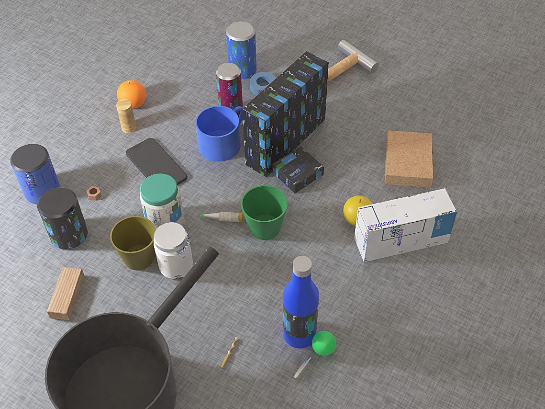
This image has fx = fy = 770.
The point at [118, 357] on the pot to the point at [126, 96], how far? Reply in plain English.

It comes to 0.61 m.

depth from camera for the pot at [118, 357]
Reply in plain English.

Its depth is about 1.37 m.

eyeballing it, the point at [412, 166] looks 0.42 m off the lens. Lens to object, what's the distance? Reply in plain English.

Maybe 1.6 m.

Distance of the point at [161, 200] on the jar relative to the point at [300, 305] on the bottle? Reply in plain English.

Roughly 0.35 m.

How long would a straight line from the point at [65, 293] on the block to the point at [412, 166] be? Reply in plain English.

Roughly 0.73 m.

